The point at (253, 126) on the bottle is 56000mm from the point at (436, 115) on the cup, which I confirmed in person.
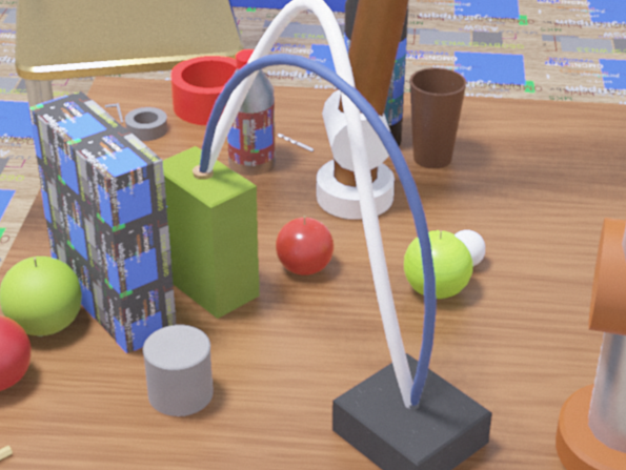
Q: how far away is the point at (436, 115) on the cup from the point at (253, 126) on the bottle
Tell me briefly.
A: About 217mm, going by the photo. Is 56000mm a typo?
